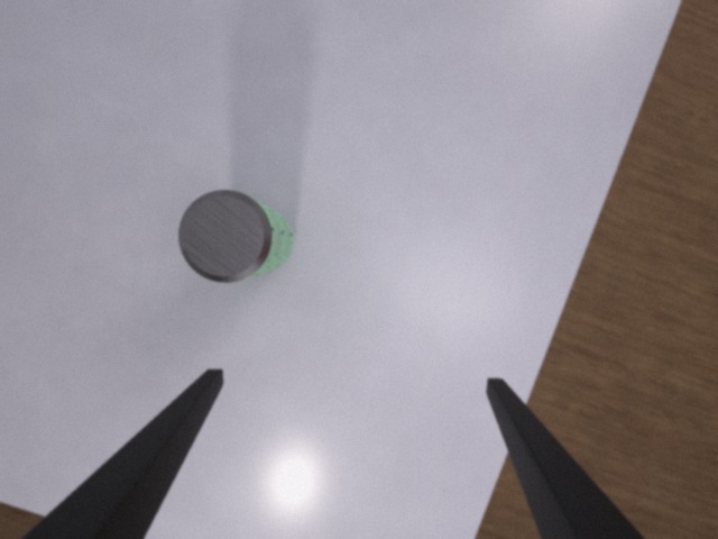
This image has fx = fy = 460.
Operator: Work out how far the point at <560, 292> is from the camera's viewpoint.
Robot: About 40.6cm.
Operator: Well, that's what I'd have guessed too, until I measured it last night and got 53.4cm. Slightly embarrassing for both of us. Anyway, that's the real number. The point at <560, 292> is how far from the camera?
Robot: 53.4cm.
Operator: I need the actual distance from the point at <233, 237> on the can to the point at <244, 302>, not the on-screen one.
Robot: About 19.2cm.
